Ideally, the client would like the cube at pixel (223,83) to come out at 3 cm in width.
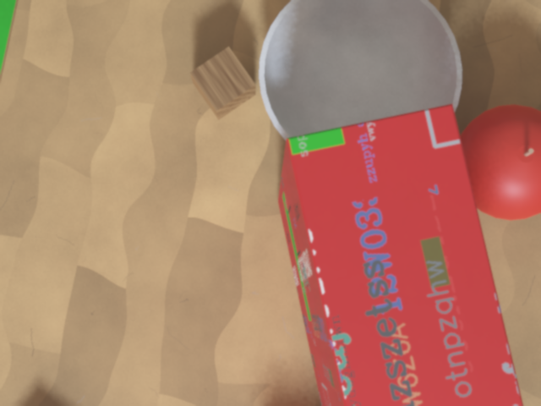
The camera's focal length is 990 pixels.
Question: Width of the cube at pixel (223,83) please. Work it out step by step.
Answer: Depth ≈ 56.5 cm
Endpoints: (203, 97), (243, 69)
Apparent span = √((243 - 203)² + (97 - 69)²) = 49 px
True span = depth · apparent span / focal length = 56.5 · 49 / 990 = 2.8 cm
